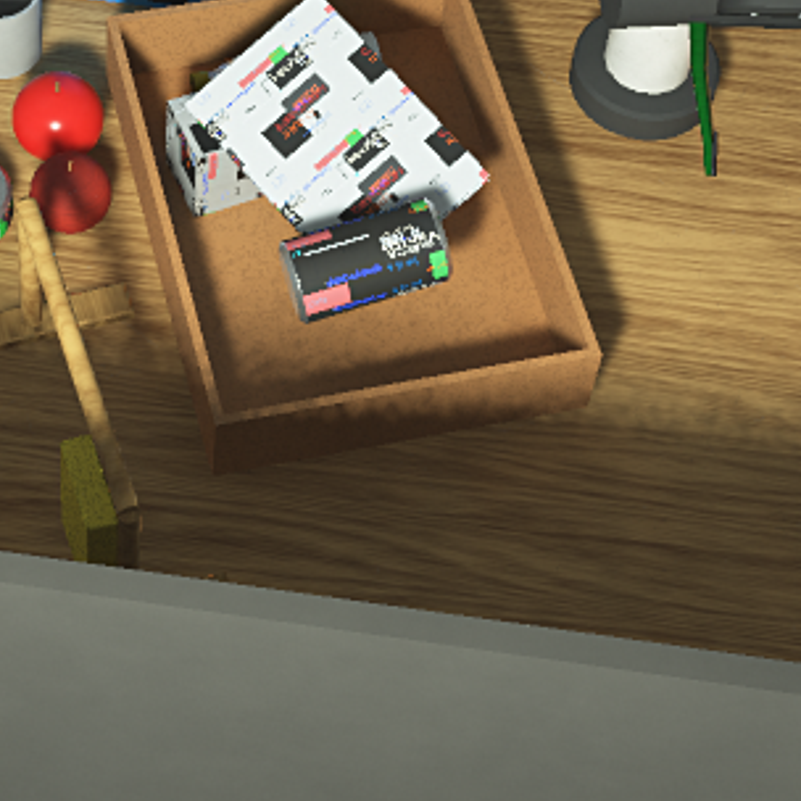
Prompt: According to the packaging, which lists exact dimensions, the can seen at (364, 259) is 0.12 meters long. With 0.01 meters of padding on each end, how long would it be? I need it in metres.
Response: 0.14 meters

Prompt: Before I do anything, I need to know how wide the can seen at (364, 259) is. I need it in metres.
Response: 0.07 meters

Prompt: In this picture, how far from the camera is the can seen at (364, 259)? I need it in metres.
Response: 1.97 meters

